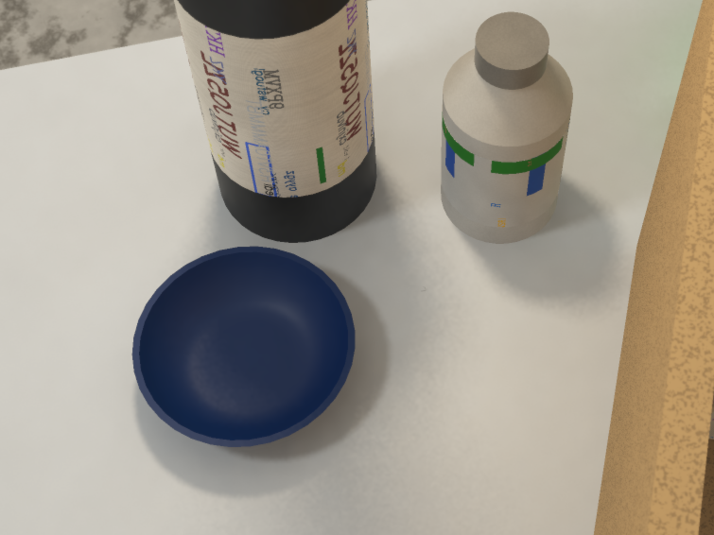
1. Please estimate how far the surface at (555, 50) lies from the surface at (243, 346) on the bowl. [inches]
Estimated: 8.9 inches.
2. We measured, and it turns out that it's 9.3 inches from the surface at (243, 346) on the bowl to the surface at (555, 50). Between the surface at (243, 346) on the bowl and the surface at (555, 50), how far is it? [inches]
No need to estimate: it's 9.3 inches.
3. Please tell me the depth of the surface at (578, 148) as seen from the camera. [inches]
The depth is 26.8 inches.
